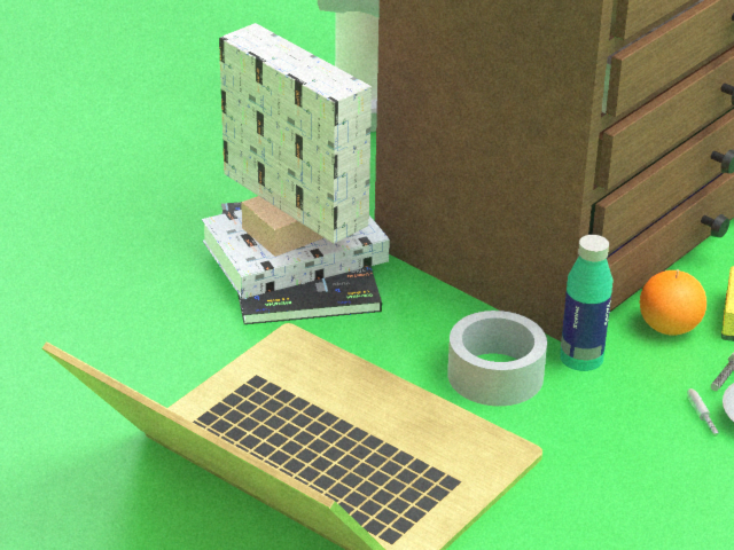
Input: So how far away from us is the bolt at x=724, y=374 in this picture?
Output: About 1.85 meters.
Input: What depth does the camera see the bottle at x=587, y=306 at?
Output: 1.82 meters.
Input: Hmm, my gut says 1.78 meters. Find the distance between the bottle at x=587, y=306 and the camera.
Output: Around 1.82 meters.
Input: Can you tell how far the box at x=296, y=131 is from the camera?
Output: Depth: 1.88 meters.
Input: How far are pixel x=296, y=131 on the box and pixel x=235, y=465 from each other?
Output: 0.47 meters
